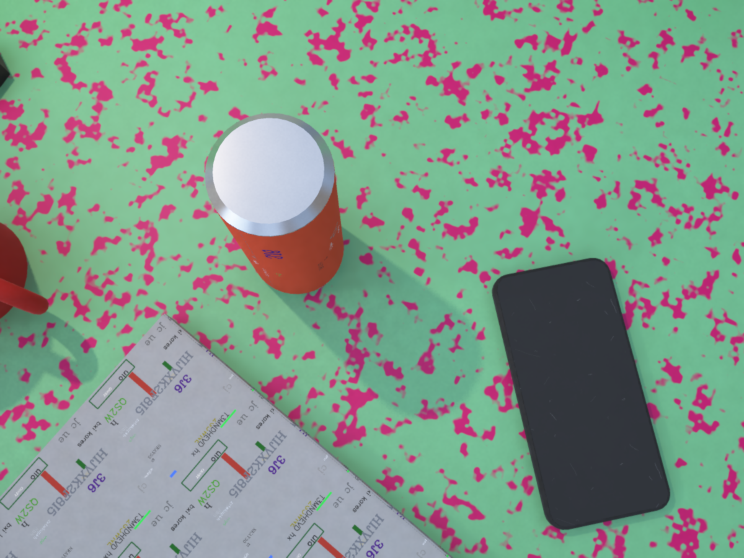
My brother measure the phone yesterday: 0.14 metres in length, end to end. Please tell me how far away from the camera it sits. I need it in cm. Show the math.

True size = 14.0 cm (as stated)
Endpoints: (550, 265), (611, 519)
Apparent size = sqrt((611 - 550)**2 + (519 - 265)**2) = 261 px
Focal length ~ 750 px
Distance from the camera = focal length * true size / apparent size = 750 * 14.0 / 261 = 40.2 cm
